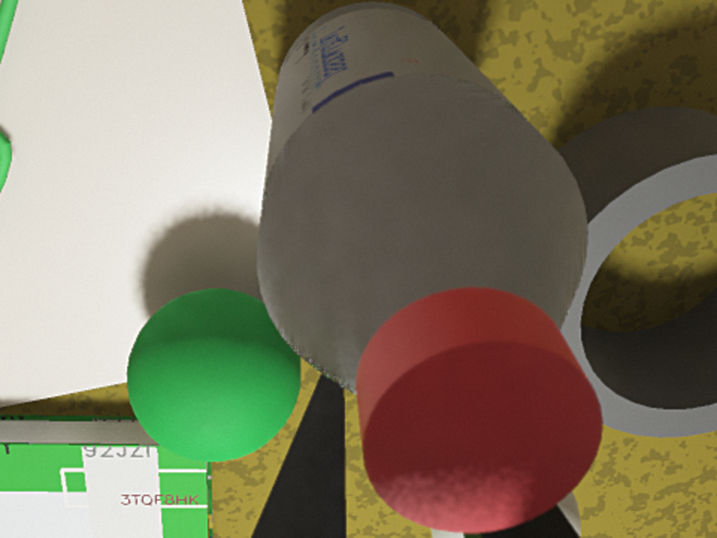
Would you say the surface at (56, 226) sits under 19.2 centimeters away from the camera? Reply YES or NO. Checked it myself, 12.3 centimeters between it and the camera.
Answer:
YES
